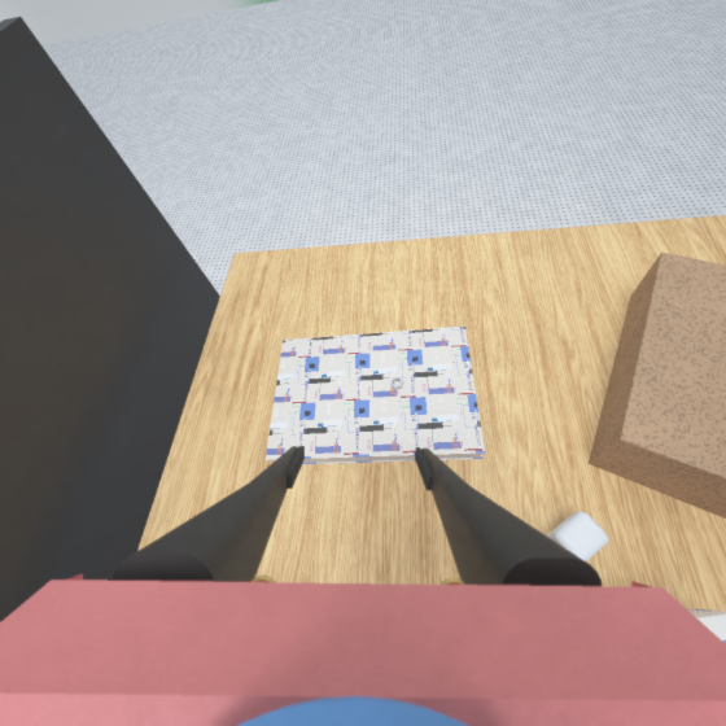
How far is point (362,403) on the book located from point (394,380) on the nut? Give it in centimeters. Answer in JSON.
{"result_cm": 4.5}
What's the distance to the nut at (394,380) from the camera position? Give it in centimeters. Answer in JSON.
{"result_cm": 41.5}
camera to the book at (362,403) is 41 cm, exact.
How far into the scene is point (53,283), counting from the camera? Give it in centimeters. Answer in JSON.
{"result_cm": 39.2}
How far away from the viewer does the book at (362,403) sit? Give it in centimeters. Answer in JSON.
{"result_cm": 41}
